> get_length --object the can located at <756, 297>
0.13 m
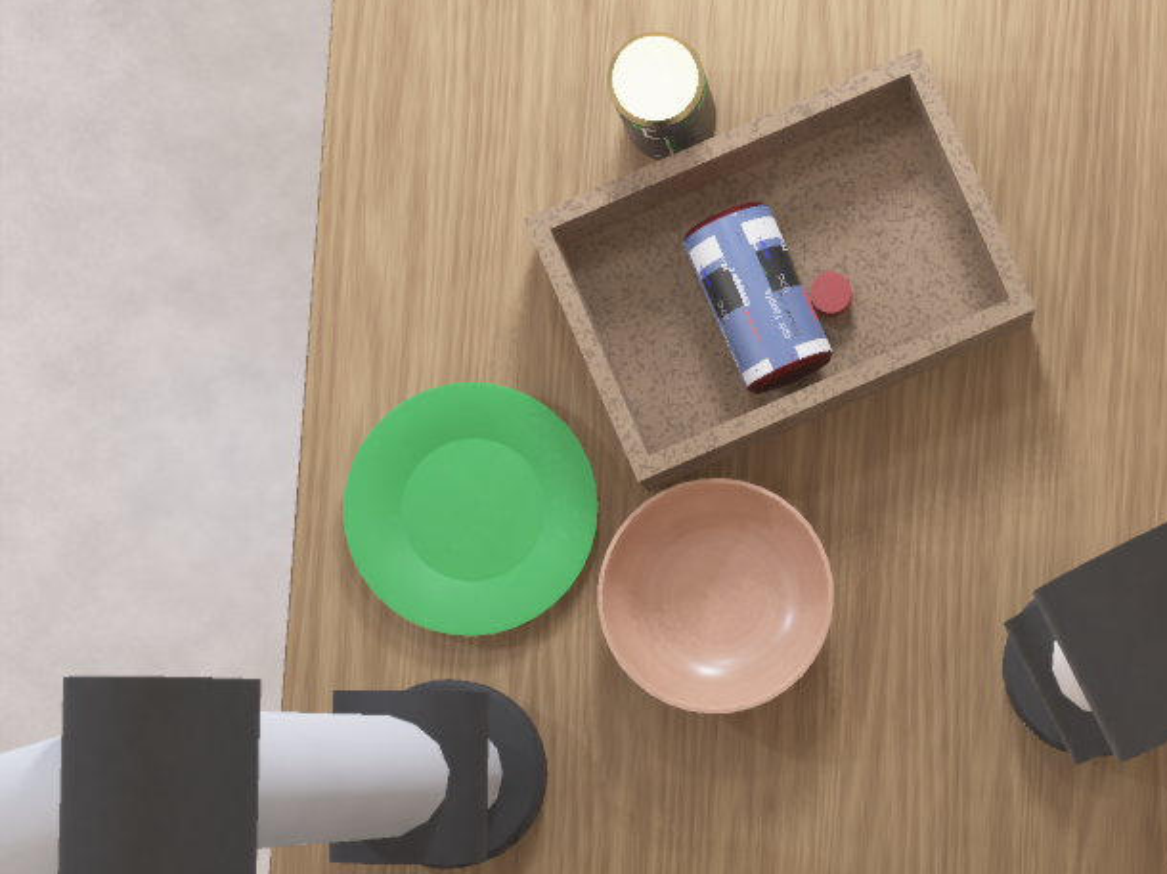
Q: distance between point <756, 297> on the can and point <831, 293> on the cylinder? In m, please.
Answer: Approximately 0.07 m
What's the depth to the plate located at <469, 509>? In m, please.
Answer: Approximately 2 m
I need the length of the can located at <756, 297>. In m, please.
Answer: 0.13 m
